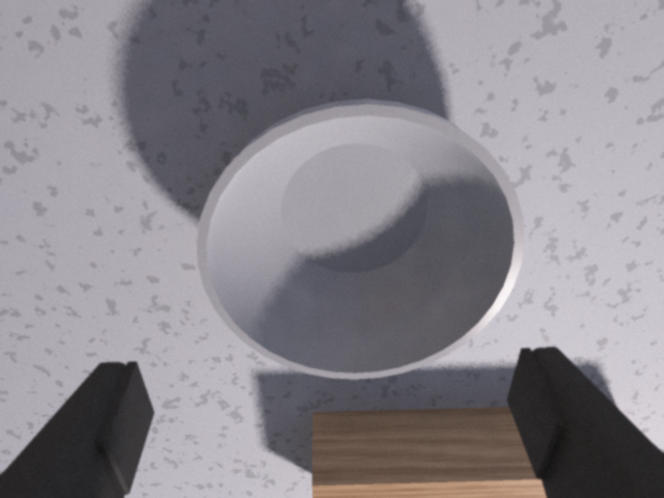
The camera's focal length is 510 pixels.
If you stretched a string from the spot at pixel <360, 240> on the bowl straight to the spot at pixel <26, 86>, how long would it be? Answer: 4.8 inches
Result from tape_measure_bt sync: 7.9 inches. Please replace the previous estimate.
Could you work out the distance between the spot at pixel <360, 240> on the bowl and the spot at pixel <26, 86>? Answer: 7.9 inches
